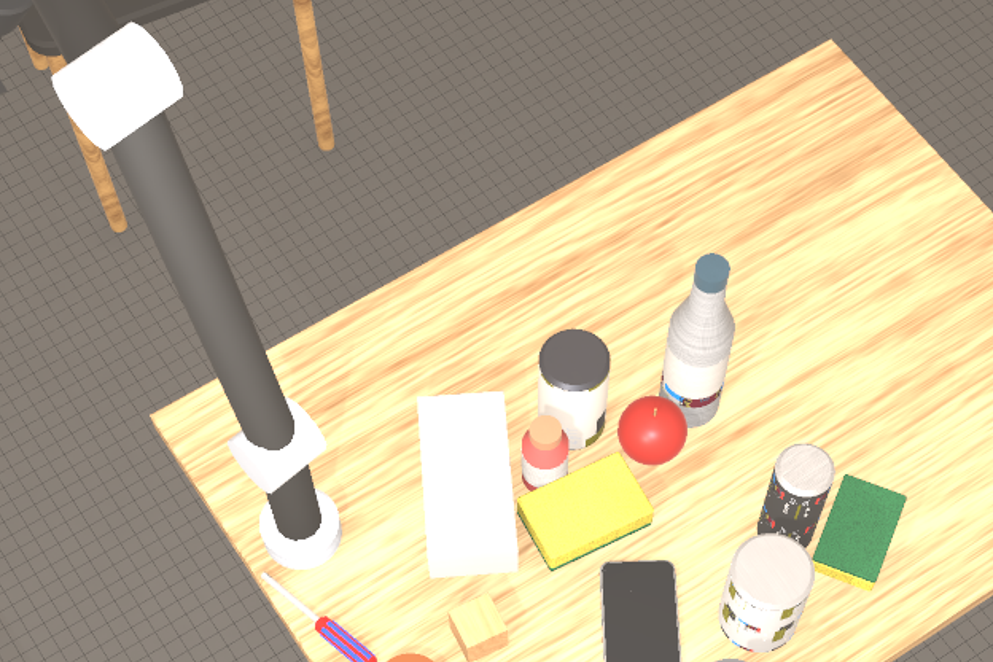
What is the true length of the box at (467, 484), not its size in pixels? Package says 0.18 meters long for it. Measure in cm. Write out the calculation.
Real size ≈ 18.0 cm (your figure)
No estimate is needed, so the answer is 18.0 cm.
